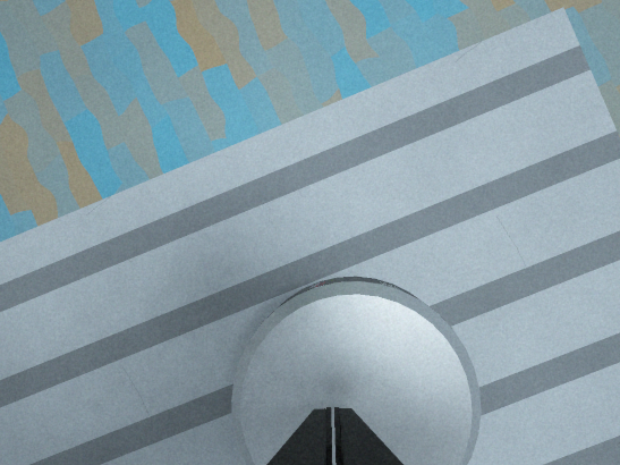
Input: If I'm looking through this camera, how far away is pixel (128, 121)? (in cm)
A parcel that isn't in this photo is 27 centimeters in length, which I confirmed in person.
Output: around 20.4 cm
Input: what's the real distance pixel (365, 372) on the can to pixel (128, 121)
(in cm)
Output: around 14 cm
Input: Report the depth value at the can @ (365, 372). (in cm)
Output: around 15.9 cm
